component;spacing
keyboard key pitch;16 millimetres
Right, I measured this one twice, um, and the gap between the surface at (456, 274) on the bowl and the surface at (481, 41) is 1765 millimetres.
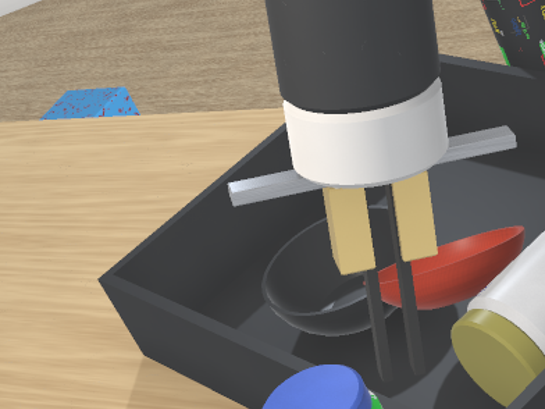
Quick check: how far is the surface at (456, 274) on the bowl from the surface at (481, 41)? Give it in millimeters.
1765 millimetres
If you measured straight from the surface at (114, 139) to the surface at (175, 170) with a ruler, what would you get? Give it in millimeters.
95 millimetres
